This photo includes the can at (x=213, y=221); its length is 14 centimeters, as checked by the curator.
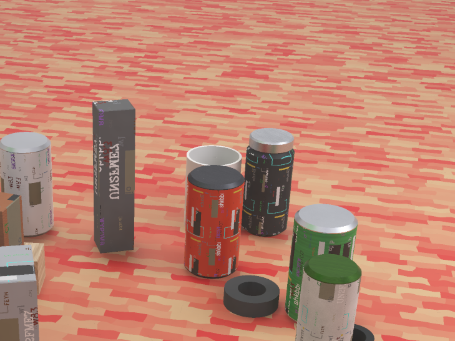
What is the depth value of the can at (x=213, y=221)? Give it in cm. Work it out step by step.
True span = 14.0 cm (from the question)
Edges: (210, 278), (216, 165)
Apparent span = sqrt((216 - 210)**2 + (278 - 165)**2) = 113 px
Focal length ~ 910 px
Distance = focal length * true span / apparent span = 910 * 14.0 / 113 = 112.7 cm
